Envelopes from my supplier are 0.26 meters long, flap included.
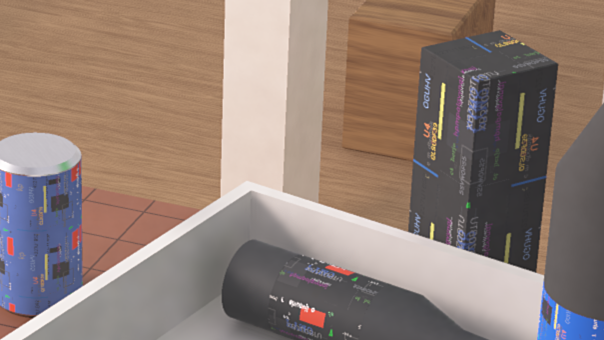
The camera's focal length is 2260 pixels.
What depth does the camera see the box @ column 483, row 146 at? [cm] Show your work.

True size ~ 9.7 cm
Edges: (414, 140), (548, 154)
Size in pixels = sqrt((548 - 414)**2 + (154 - 140)**2) = 135 px
Distance from the camera = focal length * true size / size in pixels = 2260 * 9.7 / 135 = 162.4 cm
